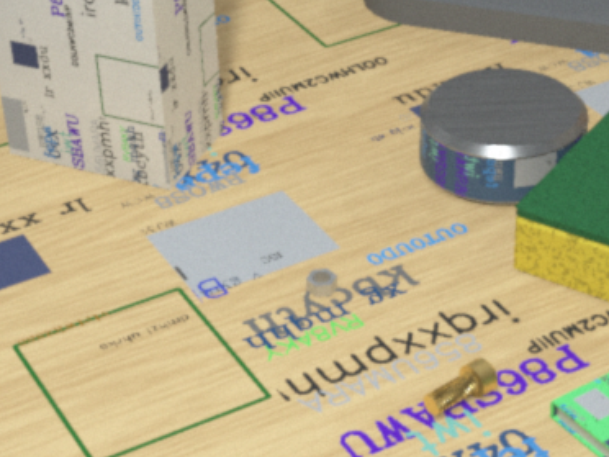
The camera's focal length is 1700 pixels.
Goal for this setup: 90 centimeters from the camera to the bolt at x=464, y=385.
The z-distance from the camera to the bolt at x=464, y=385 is 72.2 centimeters.
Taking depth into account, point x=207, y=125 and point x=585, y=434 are 29 centimeters apart.
